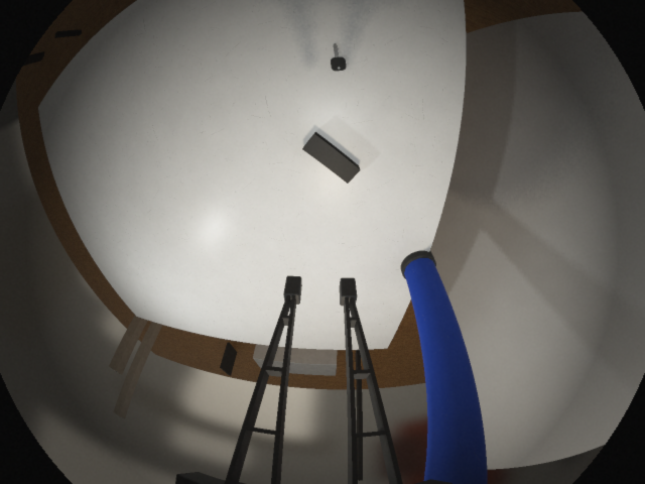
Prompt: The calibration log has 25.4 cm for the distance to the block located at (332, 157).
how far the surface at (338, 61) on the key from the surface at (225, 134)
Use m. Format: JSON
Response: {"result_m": 0.177}

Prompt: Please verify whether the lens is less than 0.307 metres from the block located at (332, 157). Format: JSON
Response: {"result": true}

